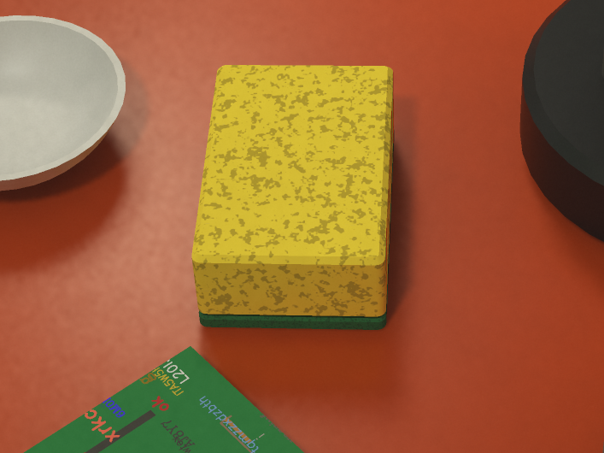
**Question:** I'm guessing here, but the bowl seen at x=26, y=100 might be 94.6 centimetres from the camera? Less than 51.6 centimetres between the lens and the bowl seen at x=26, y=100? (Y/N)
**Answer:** N

